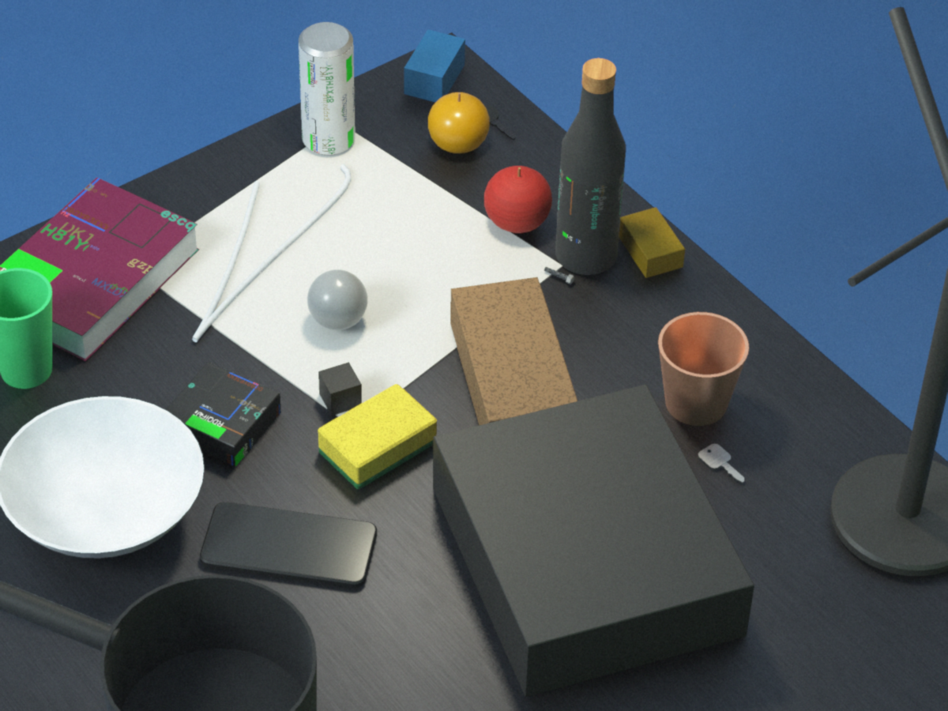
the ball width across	6 cm
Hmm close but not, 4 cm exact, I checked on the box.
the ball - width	4 cm
